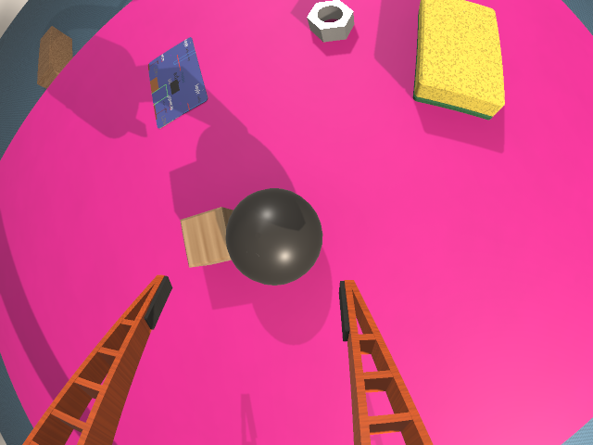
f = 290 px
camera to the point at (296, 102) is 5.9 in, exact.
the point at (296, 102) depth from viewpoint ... 5.9 in
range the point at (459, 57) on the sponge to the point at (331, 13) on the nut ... 3.2 in
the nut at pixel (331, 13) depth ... 5.7 in
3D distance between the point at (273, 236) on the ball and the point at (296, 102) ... 3.3 in
